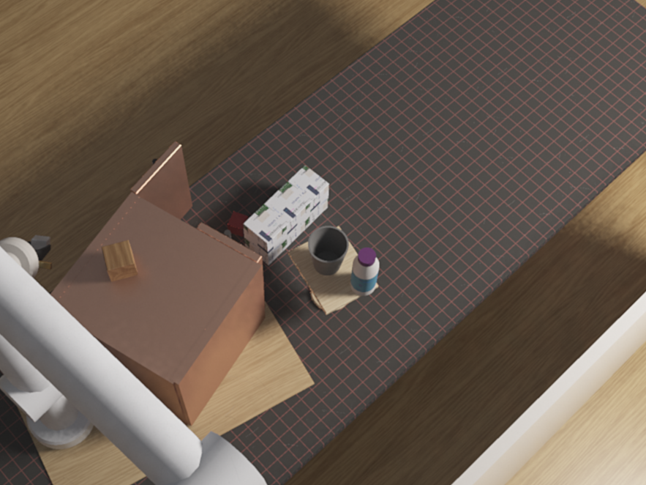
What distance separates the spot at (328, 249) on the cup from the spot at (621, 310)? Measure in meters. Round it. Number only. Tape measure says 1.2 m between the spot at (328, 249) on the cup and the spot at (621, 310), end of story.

1.2

